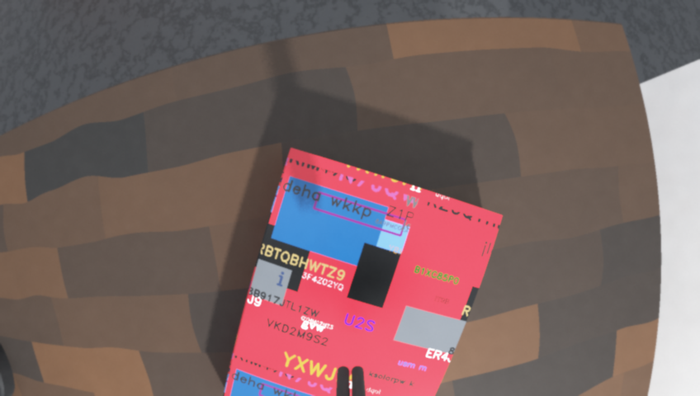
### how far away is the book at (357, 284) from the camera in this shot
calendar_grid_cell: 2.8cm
18.4cm

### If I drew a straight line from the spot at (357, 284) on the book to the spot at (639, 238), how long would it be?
21.5cm

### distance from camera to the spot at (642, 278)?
20.4cm

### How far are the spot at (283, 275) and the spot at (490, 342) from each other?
14cm

